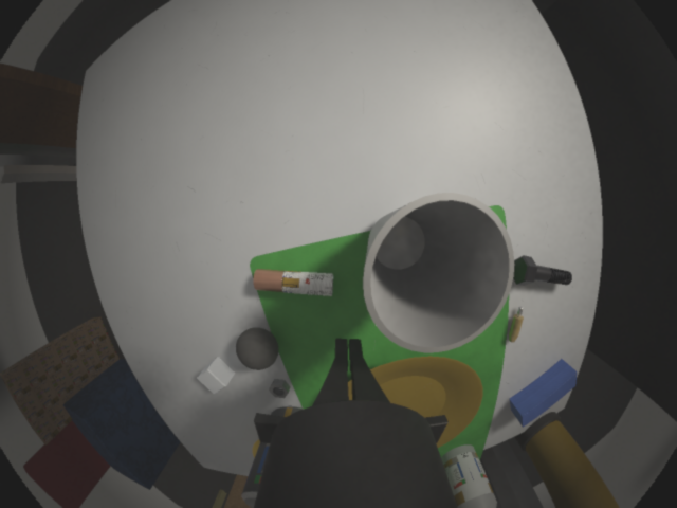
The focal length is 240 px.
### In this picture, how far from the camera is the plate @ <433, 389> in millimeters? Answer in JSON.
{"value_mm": 221}

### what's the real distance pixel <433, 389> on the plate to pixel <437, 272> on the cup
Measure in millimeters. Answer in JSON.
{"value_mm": 152}

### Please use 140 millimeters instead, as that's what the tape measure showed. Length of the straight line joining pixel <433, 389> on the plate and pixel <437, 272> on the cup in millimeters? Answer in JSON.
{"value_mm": 140}

